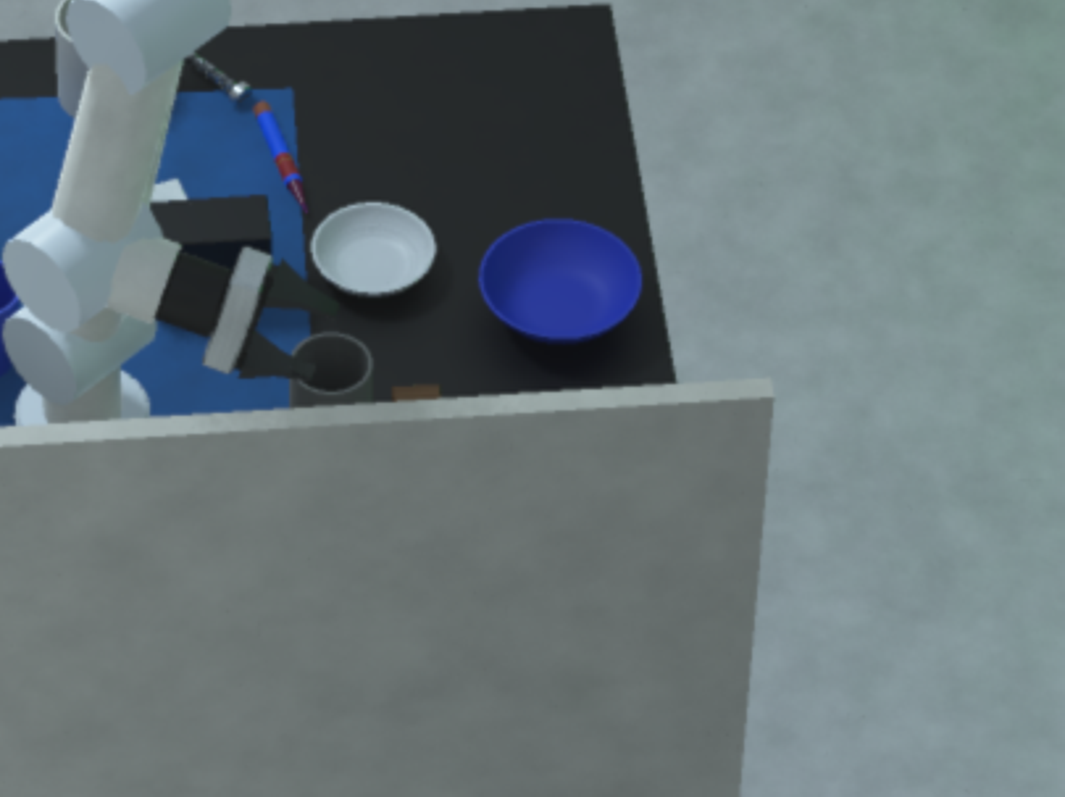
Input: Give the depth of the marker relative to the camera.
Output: I'd say 5.44 m.
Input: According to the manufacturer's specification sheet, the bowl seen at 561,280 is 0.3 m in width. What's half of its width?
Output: It works out to 0.15 m.
